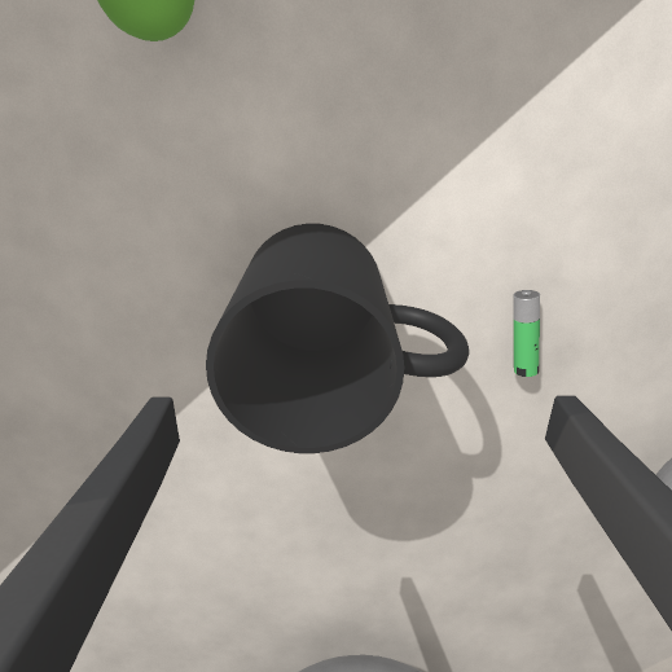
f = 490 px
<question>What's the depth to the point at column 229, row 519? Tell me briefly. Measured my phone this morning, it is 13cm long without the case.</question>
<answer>That's 35.1cm.</answer>
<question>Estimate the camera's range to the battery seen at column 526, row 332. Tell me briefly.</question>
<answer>I'd say 27.5cm.</answer>
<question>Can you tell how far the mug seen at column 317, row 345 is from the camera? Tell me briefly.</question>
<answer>Maybe 28.9cm.</answer>
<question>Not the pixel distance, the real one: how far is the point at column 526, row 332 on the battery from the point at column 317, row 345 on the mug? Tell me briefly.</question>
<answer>11.9cm or so.</answer>
